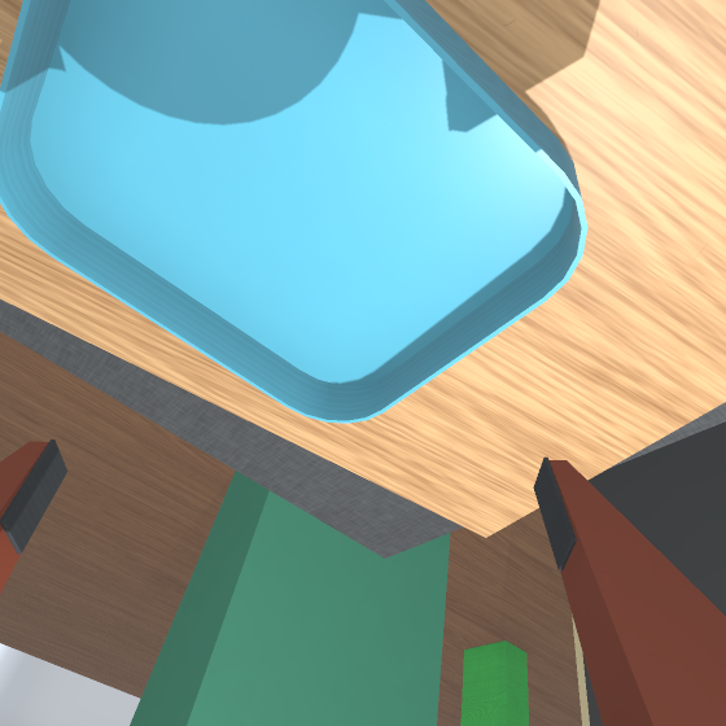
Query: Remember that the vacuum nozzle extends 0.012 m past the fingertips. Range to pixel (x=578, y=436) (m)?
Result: I'd say 0.305 m.
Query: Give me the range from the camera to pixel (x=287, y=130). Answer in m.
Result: Roughly 0.214 m.
